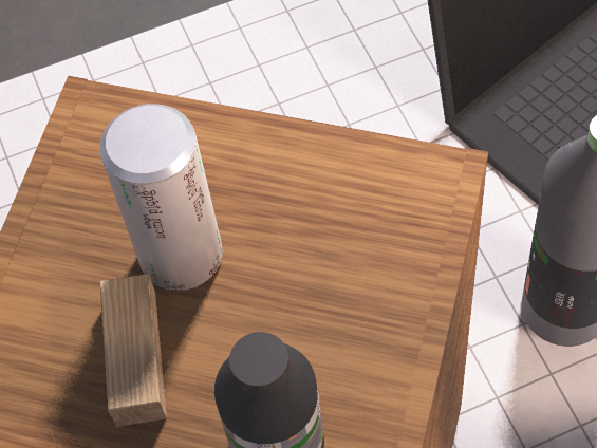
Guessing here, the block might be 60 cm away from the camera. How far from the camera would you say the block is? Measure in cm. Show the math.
Real span ≈ 9.0 cm
Edge pixels: (125, 277), (138, 423)
Span in pixels = √((138 - 125)² + (423 - 277)²) = 147 px
Focal length ≈ 1300 px
Depth = focal length × real span / span in pixels = 1300 × 9.0 / 147 = 79.6 cm
